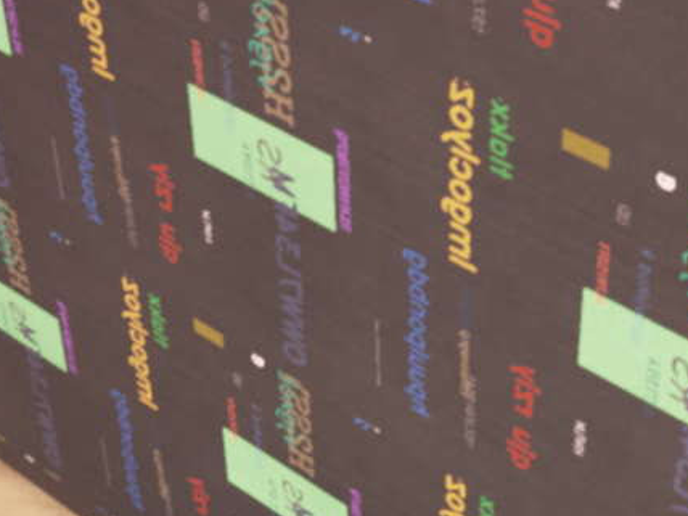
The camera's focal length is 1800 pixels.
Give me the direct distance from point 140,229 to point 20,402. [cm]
10.5 cm

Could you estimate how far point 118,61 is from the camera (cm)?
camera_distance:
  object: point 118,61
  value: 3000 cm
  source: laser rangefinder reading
Roughly 35.2 cm. The 3000 cm figure must have the wrong number or unit.

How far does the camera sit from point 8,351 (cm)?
45.5 cm

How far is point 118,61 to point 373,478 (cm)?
9.8 cm

